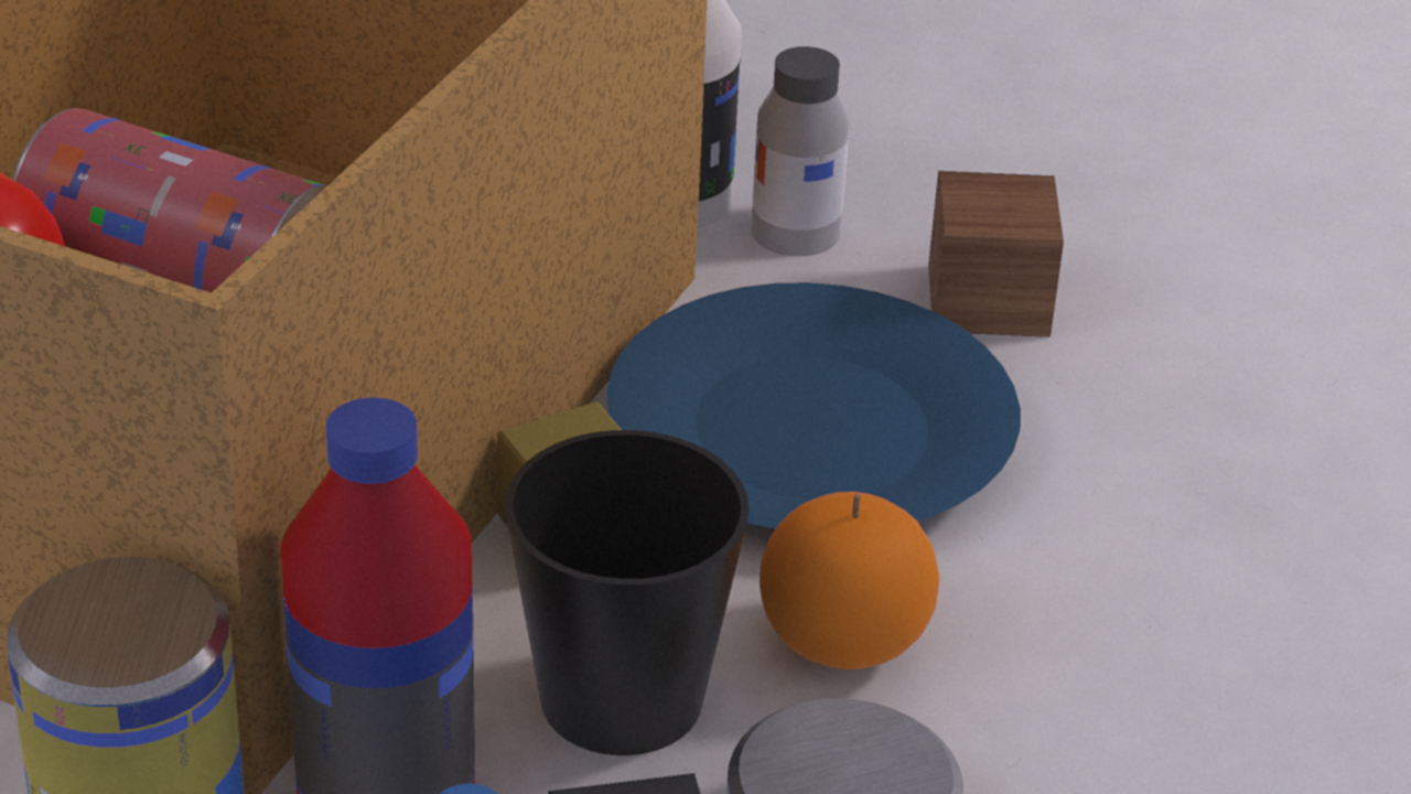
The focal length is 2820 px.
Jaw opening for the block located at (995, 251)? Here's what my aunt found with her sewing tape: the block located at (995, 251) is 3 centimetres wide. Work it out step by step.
Physical size = 3.0 cm, as given
So the width is 3.0 cm.
